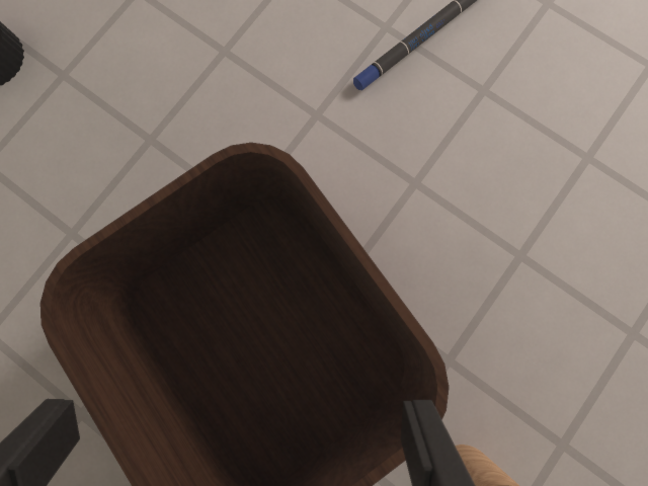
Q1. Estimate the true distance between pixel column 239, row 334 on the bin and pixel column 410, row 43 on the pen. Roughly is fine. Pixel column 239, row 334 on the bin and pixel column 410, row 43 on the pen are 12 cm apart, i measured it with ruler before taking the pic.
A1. 12 cm

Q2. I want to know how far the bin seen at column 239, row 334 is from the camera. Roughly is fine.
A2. 15 cm

